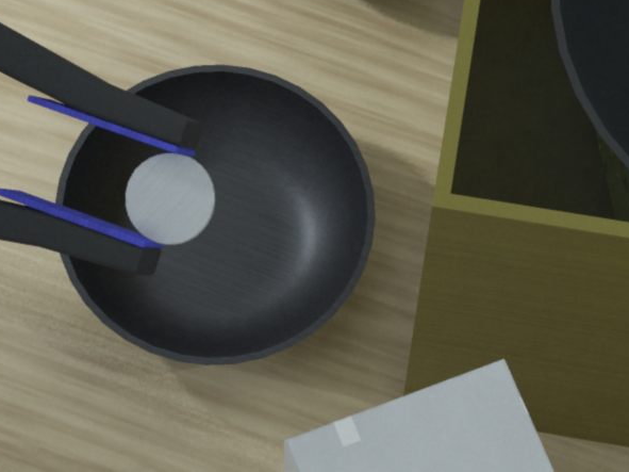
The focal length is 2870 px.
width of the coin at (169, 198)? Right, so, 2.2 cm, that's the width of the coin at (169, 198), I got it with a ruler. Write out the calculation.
Actual size ≈ 2.2 cm (given)
So the width is 2.2 cm.
